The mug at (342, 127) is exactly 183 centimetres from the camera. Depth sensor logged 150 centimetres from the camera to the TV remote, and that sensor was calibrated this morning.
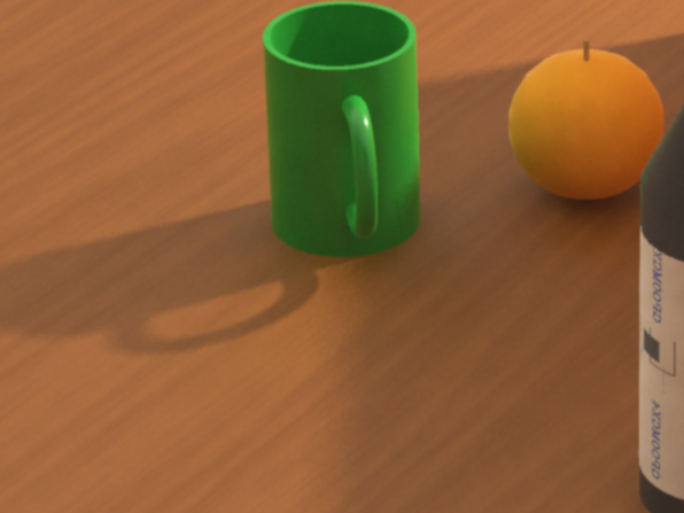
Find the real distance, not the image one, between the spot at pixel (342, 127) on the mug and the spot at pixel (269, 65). 4 centimetres.
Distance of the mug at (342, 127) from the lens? 183 centimetres.
